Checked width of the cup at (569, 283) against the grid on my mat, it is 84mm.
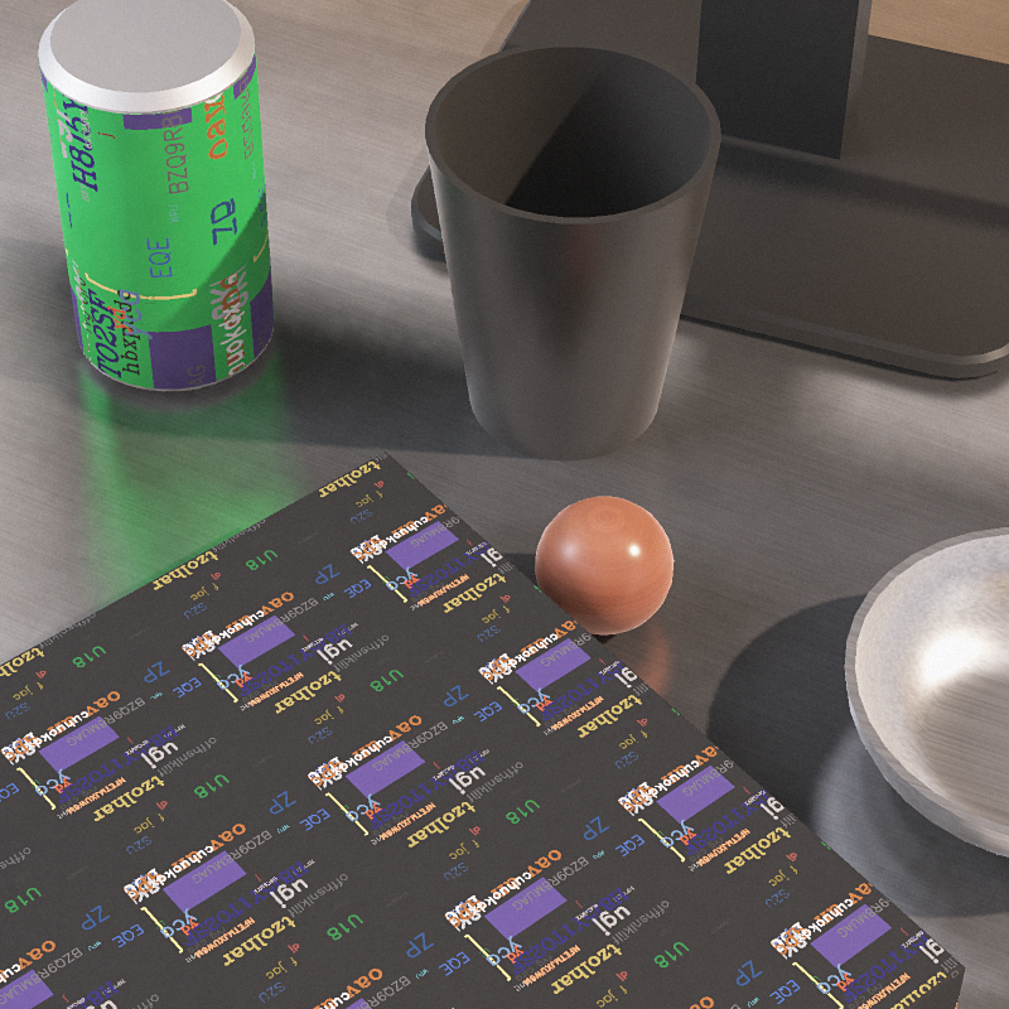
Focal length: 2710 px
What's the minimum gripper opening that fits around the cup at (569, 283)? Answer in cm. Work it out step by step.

Actual span: about 8.4 cm (as stated)
So the width is 8.4 cm.
